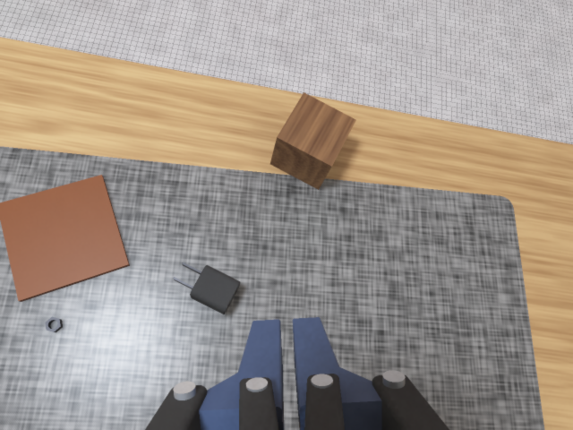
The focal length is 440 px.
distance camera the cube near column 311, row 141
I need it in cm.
34
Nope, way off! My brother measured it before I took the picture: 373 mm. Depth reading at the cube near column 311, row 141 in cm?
37.3
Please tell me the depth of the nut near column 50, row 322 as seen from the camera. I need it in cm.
34.3
